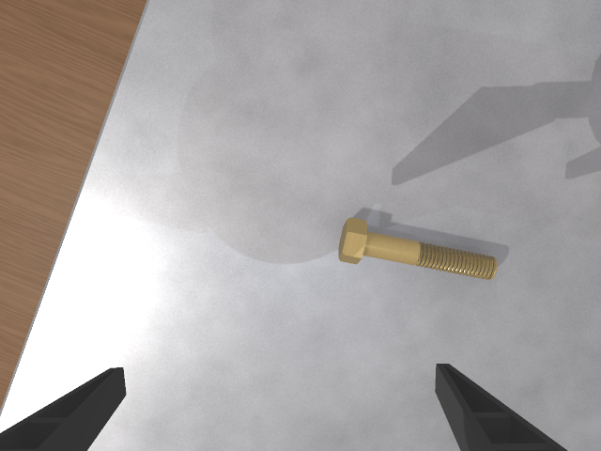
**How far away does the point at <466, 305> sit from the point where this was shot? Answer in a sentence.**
It's roughly 21.8 cm from the lens.

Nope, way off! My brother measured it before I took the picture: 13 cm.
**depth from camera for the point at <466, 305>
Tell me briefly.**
13 cm from the camera.

